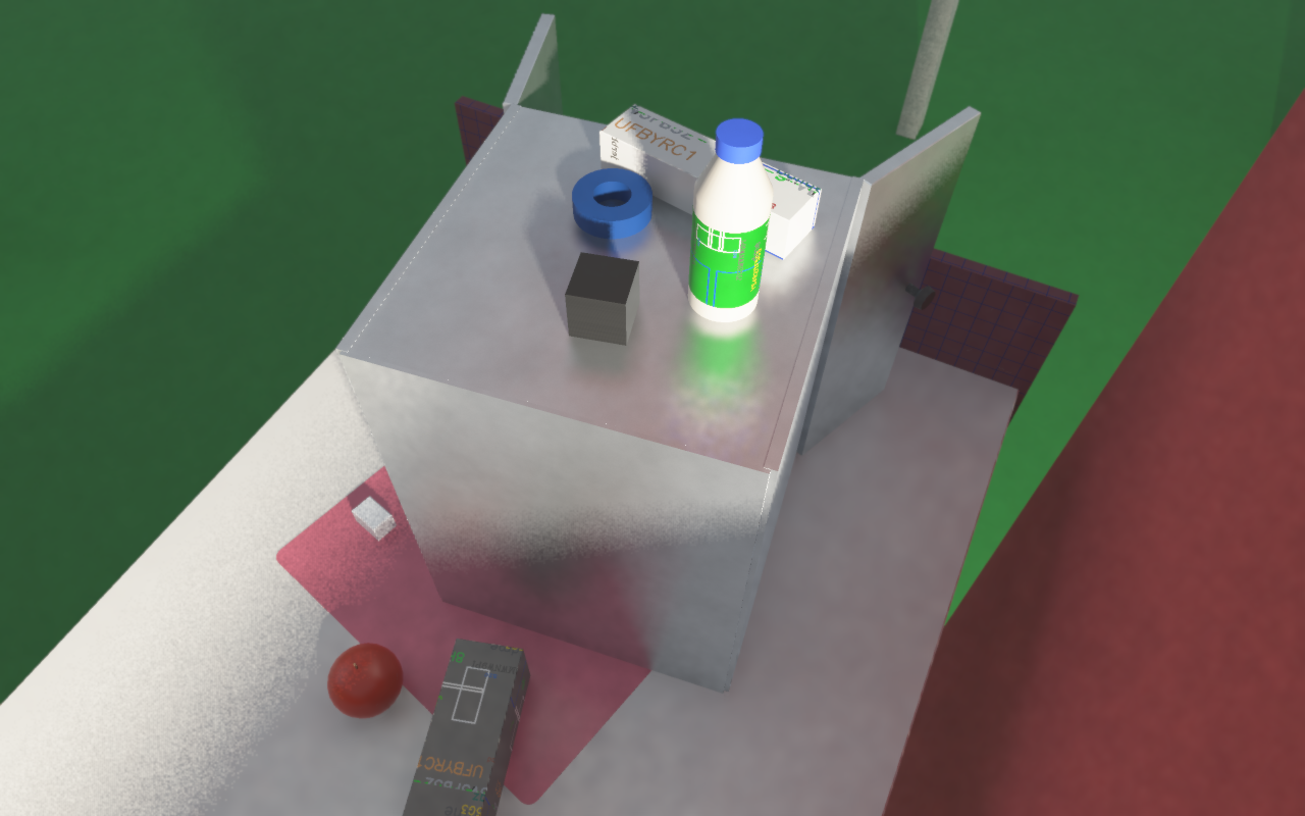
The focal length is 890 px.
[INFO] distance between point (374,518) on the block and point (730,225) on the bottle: 616 mm
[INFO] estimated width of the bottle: 52 mm
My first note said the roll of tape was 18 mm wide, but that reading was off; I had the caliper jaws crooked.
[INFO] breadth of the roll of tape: 65 mm
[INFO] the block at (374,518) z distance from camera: 1024 mm
